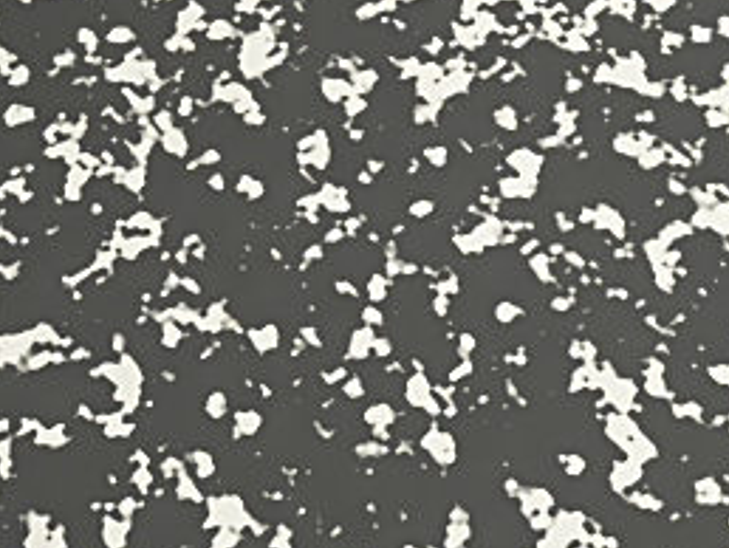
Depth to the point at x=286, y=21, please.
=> About 0.315 m from the camera.
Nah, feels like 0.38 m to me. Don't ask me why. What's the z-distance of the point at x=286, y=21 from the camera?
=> The camera is 0.315 m from the point at x=286, y=21.
